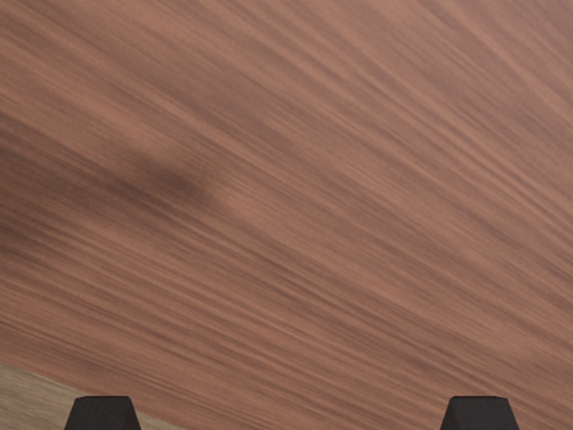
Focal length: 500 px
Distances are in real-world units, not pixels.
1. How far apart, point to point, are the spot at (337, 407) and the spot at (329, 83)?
About 0.208 m.
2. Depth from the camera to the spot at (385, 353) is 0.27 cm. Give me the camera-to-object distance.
That 0.27 cm doesn't fit this picture. I'd estimate 0.271 m.
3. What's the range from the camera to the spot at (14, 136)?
Roughly 0.192 m from the viewpoint.
